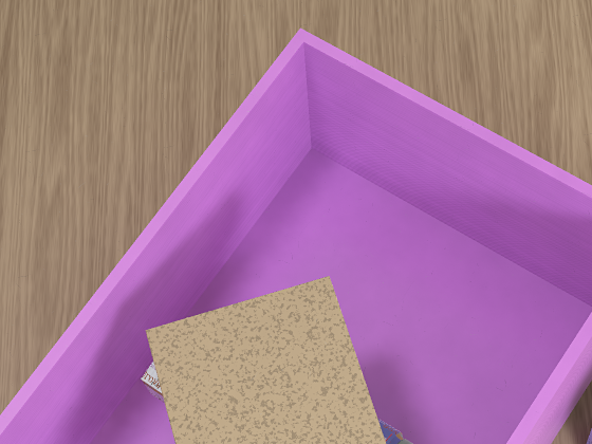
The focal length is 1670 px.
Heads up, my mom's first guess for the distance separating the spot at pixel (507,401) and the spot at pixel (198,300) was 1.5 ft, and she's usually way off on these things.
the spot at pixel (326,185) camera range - 6 ft
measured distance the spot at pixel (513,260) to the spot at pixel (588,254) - 0.4 ft
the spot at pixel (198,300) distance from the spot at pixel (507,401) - 1.1 ft
